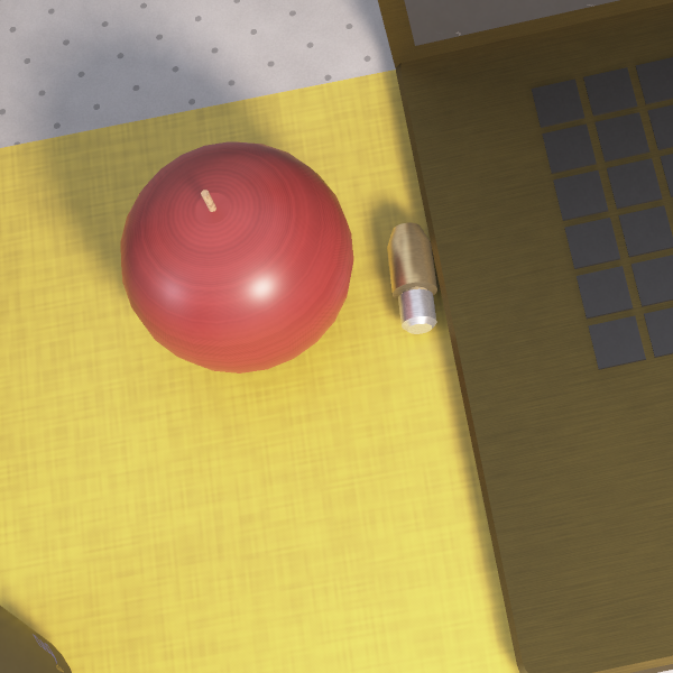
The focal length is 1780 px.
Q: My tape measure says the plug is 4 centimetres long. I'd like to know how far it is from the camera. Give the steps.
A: True size = 4.0 cm, as given
Opposite edges: (405, 223), (420, 333)
Apparent size = sqrt((420 - 405)**2 + (333 - 223)**2) = 111 px
Depth = focal length * true size / apparent size = 1780 * 4.0 / 111 = 64.1 cm
